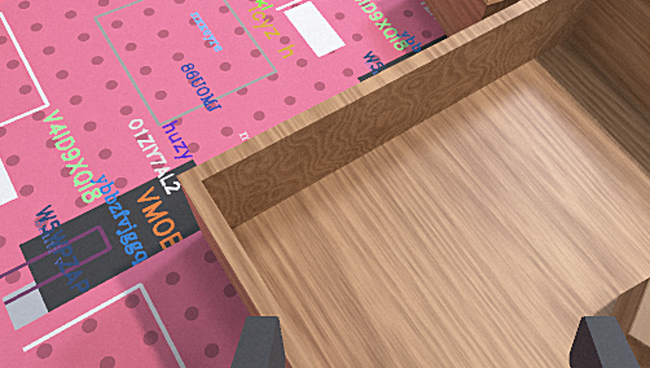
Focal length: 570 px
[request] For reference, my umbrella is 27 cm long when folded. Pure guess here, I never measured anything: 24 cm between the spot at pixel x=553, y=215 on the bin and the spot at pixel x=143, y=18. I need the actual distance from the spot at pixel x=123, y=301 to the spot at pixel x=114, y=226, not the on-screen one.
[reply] approximately 3.1 cm
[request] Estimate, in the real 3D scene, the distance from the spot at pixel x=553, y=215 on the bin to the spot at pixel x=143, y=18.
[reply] approximately 21.1 cm
